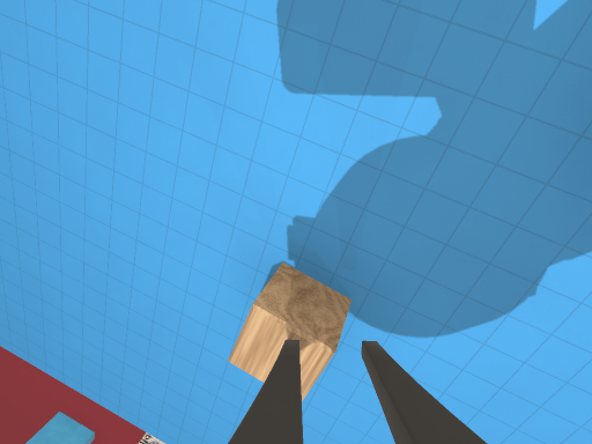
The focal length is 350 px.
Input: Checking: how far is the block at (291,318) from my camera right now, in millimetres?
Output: 152 millimetres.
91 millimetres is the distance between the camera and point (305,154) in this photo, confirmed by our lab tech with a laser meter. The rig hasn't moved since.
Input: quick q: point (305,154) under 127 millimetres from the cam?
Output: Yes.
